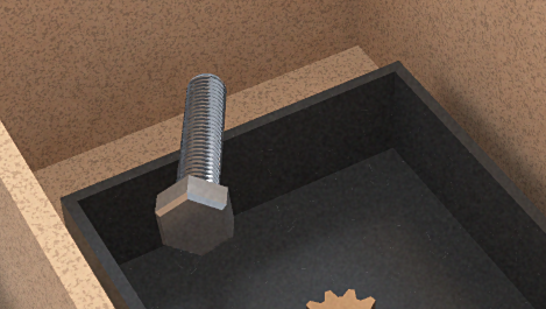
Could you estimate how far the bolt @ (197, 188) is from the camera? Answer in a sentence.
The depth is 64.6 centimetres.
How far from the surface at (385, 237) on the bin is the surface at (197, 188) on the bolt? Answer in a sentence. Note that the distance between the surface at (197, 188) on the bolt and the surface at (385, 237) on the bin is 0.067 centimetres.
Roughly 13.4 centimetres. The 0.067 centimetres figure must have the wrong number or unit.
